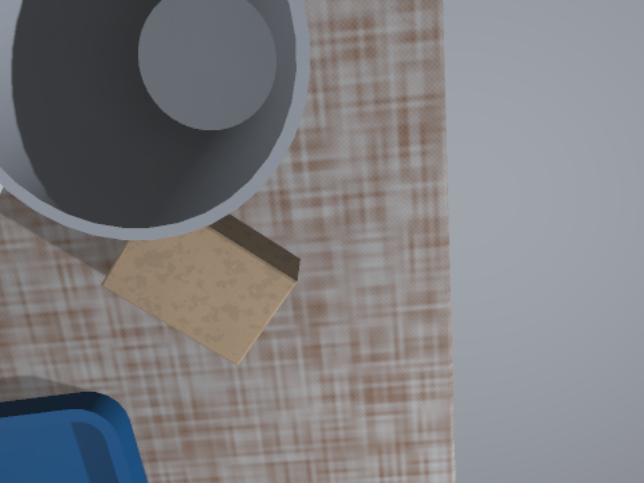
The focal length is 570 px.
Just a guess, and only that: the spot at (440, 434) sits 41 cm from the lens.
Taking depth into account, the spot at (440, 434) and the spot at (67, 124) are 20.3 cm apart.
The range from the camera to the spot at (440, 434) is 26.2 cm.
